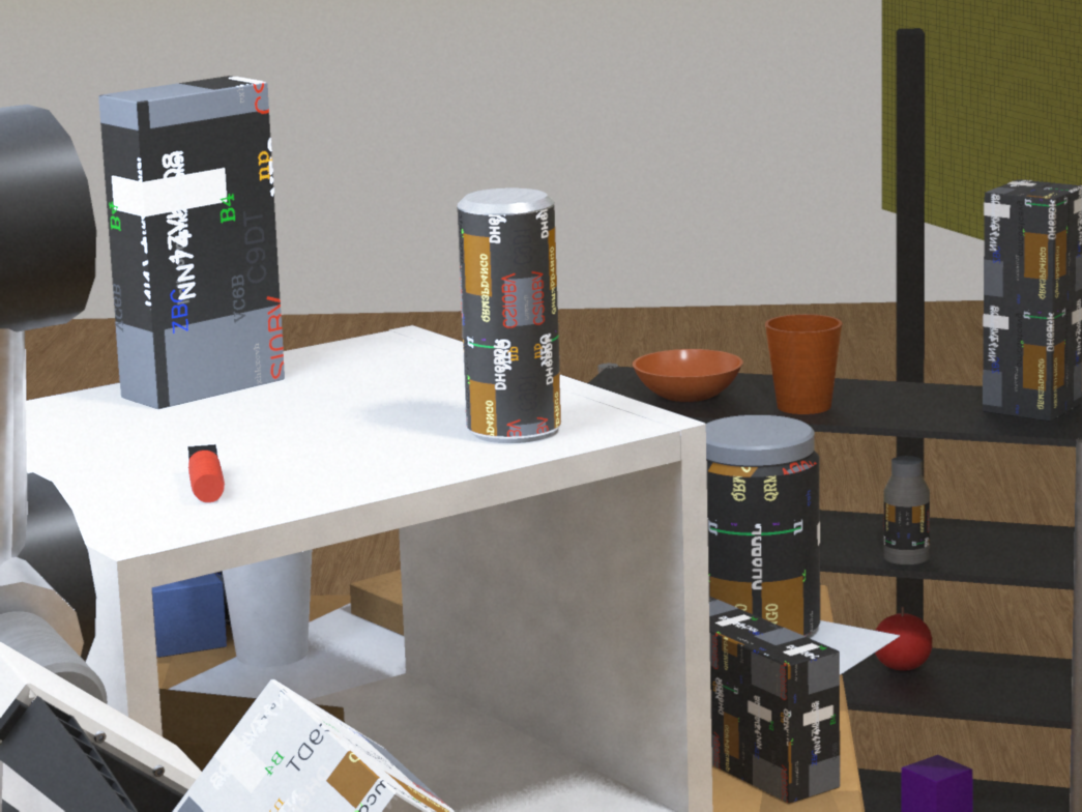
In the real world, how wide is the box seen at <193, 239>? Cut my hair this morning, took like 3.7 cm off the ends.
approx. 10 cm
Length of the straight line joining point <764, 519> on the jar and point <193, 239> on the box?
approx. 48 cm
